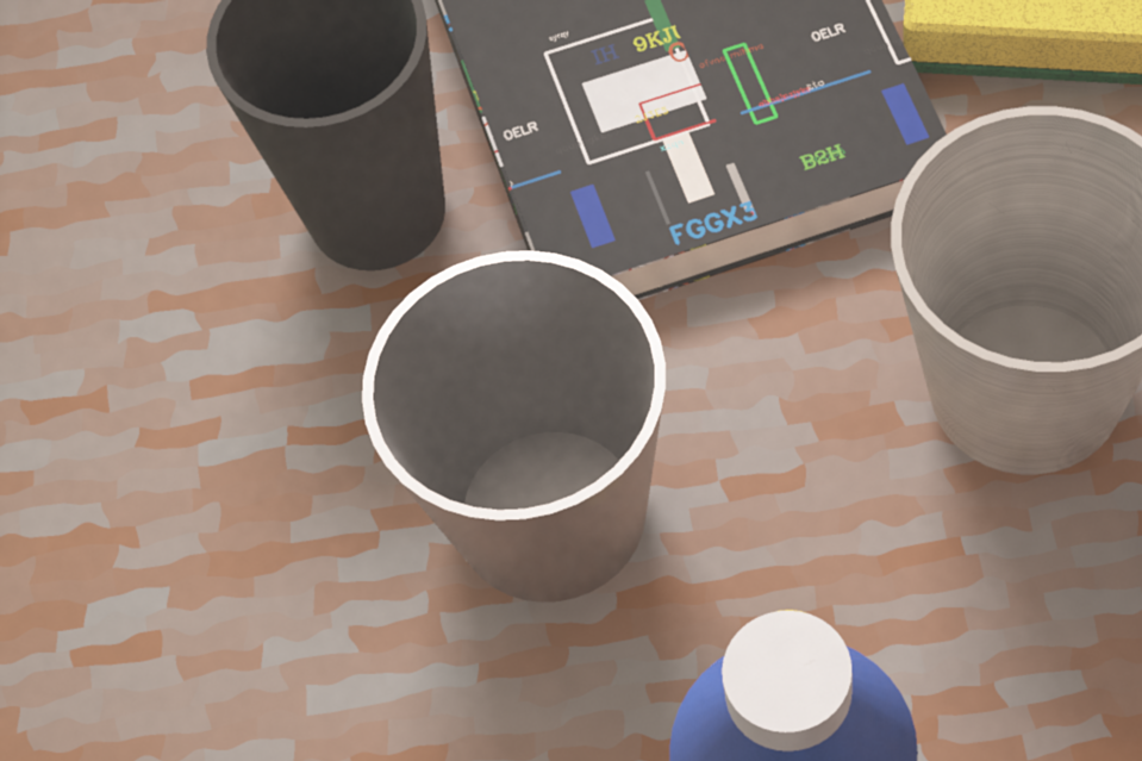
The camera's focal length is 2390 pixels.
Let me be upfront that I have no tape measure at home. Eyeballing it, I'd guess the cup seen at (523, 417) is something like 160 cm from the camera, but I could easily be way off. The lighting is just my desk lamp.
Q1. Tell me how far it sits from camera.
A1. about 77.6 cm

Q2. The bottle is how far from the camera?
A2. about 55.7 cm

